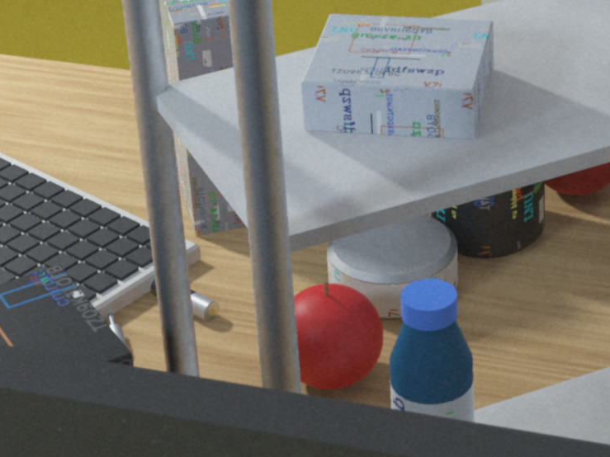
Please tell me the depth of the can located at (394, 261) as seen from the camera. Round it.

About 54 inches

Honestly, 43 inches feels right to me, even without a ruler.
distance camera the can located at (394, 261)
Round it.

About 54 inches

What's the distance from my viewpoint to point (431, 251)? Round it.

About 54 inches

